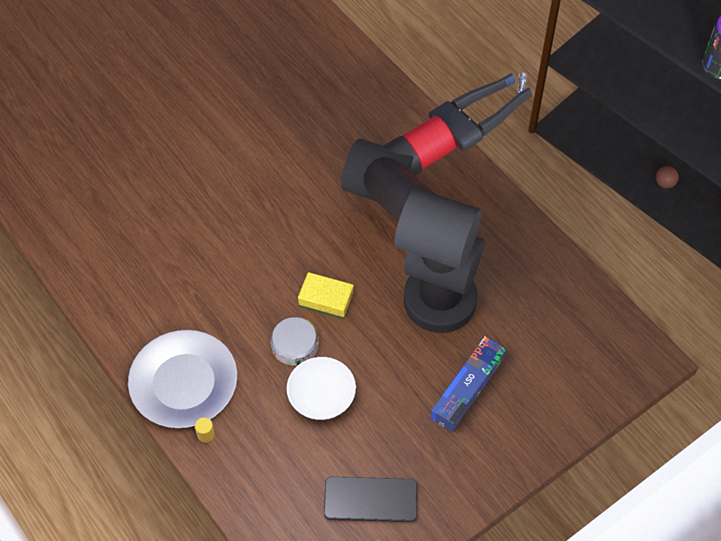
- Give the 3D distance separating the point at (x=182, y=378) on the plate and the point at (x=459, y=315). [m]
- Around 0.5 metres.
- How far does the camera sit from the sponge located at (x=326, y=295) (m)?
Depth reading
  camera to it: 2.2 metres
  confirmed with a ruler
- 2.2 metres.
